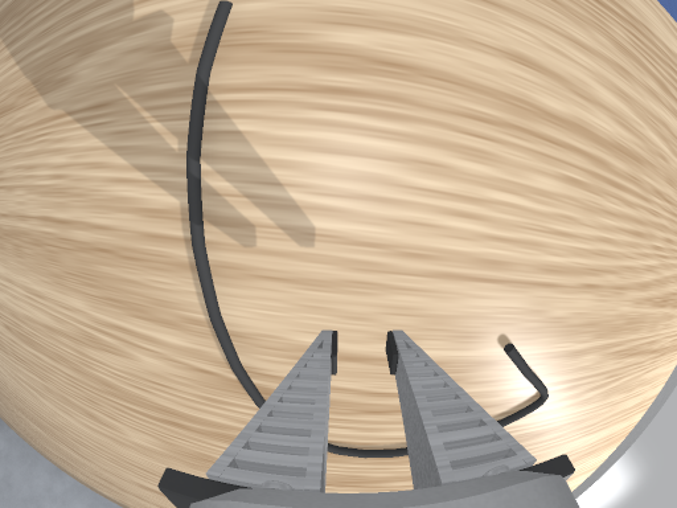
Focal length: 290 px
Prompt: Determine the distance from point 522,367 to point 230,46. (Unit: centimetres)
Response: Around 22.5 centimetres

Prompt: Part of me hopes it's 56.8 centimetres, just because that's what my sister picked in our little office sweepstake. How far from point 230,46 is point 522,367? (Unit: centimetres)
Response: Around 22.5 centimetres

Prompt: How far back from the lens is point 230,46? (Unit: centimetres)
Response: Around 9.3 centimetres

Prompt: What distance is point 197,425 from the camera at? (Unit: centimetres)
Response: Around 16.8 centimetres

